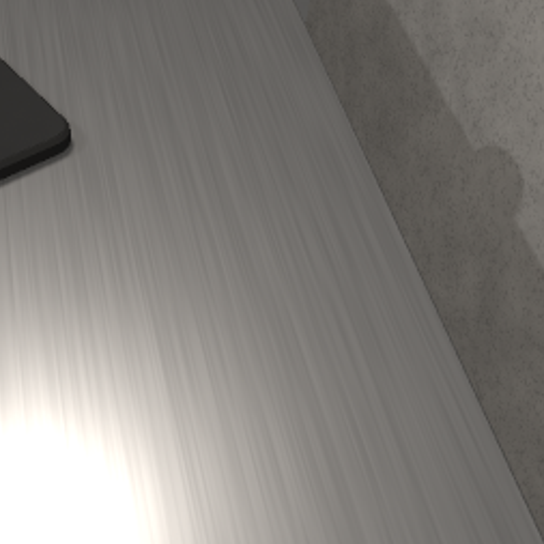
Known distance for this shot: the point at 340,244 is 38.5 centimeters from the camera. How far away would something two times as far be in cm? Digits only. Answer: 77
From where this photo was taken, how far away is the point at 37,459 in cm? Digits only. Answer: 29.4
